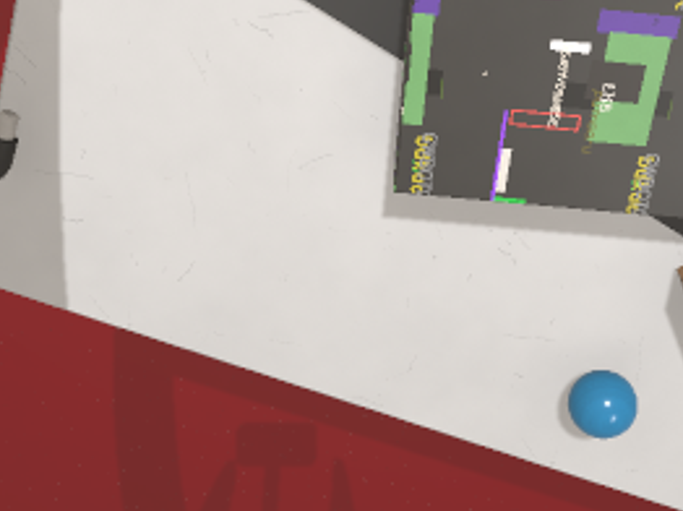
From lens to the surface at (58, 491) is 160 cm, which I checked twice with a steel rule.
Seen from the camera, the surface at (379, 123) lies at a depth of 44.2 cm.
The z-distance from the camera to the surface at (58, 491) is 160 cm.
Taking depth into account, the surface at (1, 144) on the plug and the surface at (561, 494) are 132.1 cm apart.
